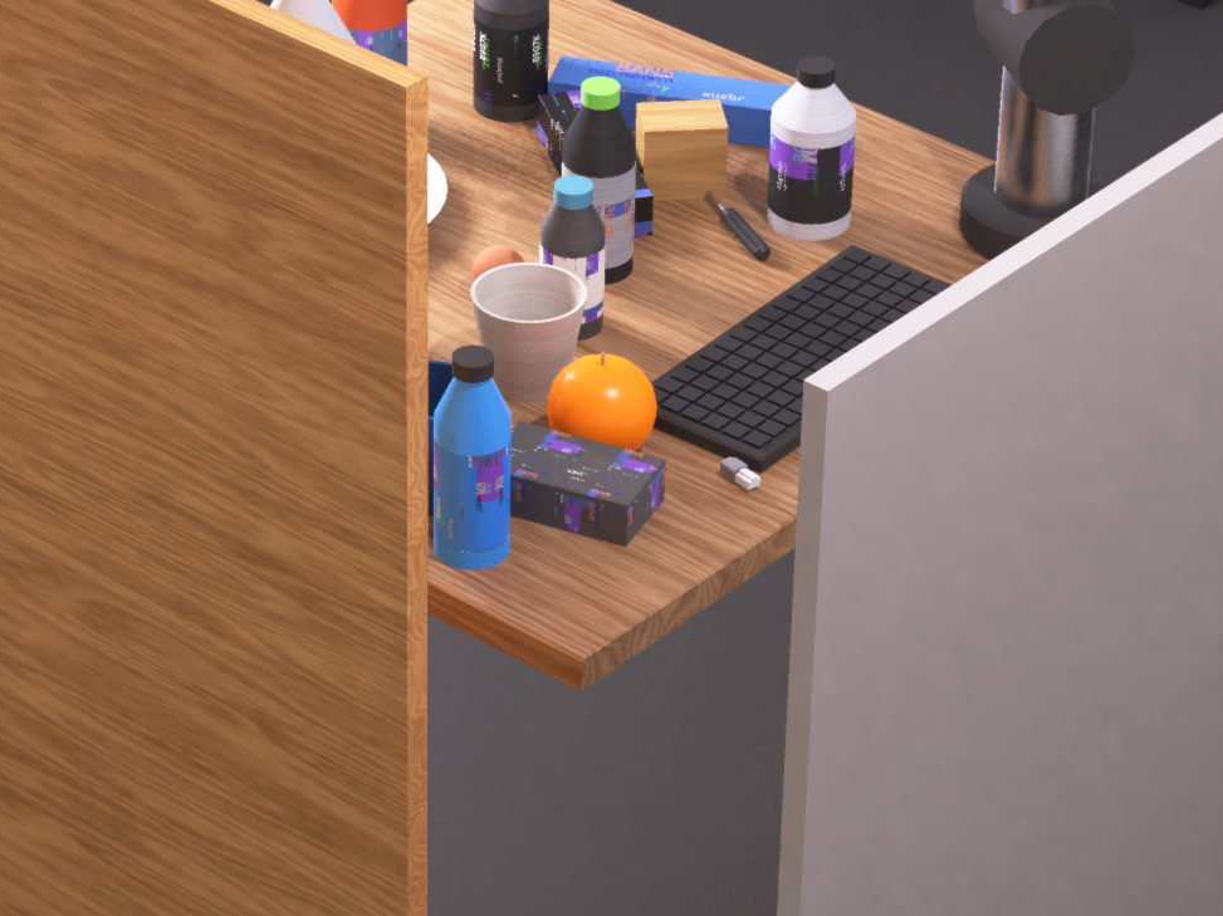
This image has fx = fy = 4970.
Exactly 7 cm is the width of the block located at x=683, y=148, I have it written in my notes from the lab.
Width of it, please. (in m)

0.07

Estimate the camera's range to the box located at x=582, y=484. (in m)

3.44

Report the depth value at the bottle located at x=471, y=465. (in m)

3.37

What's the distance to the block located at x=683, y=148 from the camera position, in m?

3.82

